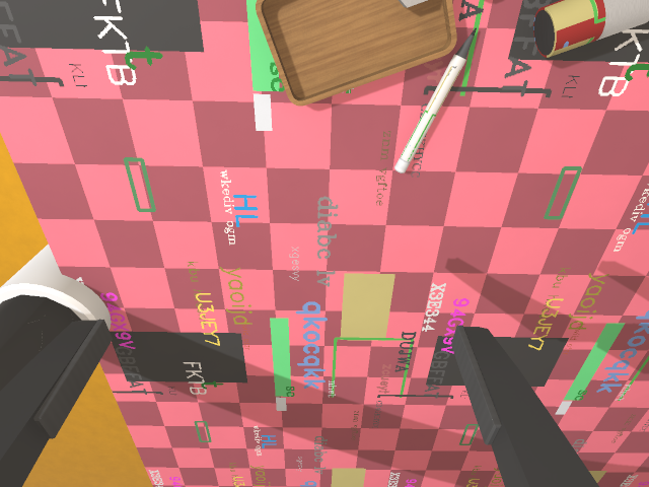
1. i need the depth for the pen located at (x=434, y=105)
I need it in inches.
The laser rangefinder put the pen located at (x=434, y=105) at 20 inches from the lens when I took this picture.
20 inches
